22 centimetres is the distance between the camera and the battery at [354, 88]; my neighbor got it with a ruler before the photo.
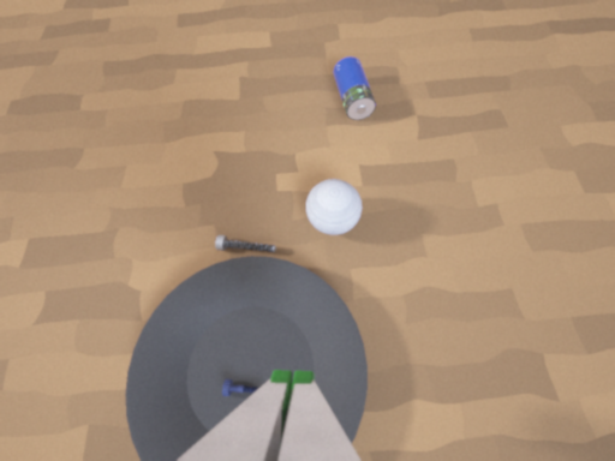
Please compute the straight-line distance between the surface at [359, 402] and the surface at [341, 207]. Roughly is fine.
Around 9 centimetres.
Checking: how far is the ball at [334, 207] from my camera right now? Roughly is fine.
Around 17 centimetres.
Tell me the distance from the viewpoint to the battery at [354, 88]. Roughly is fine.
22 centimetres.
